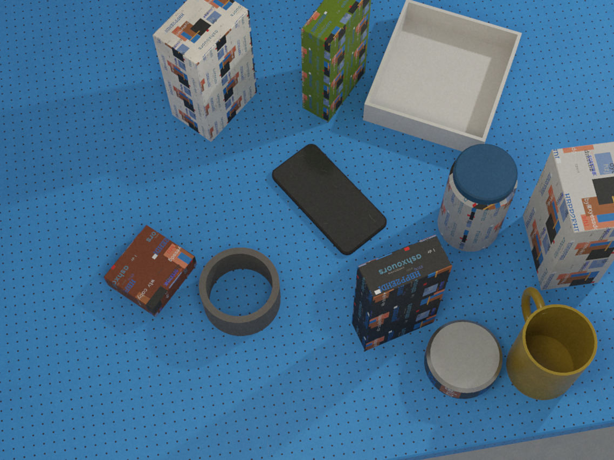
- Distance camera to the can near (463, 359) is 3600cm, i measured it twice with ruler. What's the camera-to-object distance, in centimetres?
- That 3600cm doesn't fit this picture. I'd estimate 115.8cm.
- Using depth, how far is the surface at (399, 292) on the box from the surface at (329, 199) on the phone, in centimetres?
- 24.6cm
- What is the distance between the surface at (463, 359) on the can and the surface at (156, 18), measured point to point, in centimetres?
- 61.1cm
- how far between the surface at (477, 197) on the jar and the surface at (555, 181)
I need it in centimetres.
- 8.4cm
